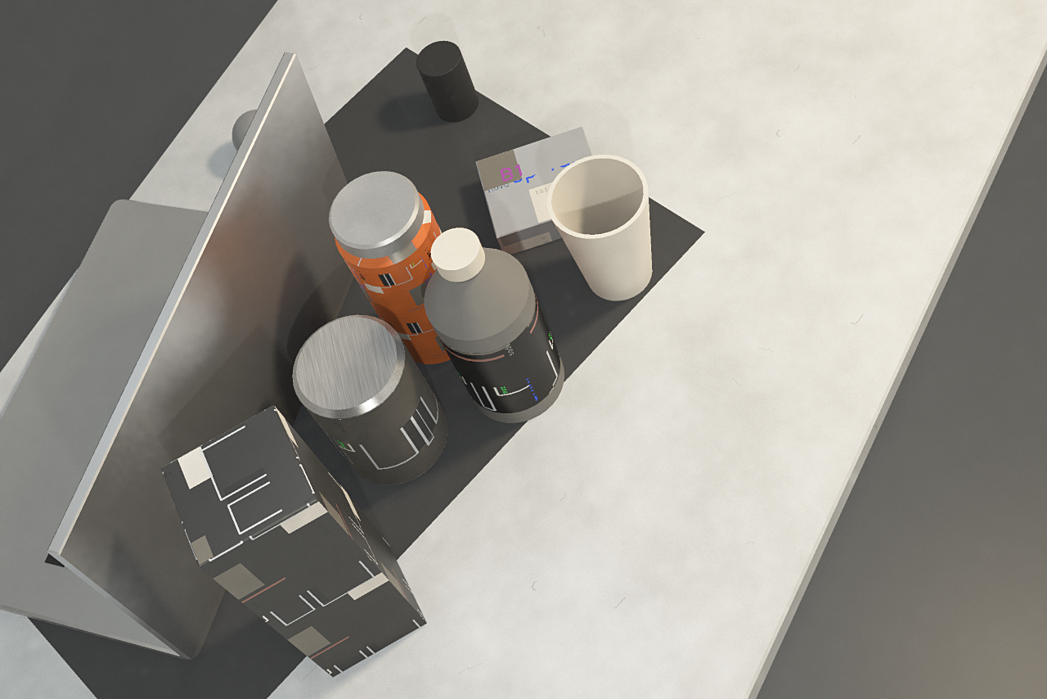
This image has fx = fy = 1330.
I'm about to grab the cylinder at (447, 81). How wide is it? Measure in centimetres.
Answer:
3.5 centimetres
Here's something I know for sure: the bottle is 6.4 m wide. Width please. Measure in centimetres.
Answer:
That 6.4 m doesn't fit this picture. I'd estimate 6.4 centimetres.
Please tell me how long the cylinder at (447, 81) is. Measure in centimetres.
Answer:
6.4 centimetres
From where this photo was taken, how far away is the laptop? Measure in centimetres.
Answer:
76.6 centimetres
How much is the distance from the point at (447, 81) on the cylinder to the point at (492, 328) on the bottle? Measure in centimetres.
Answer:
28.3 centimetres
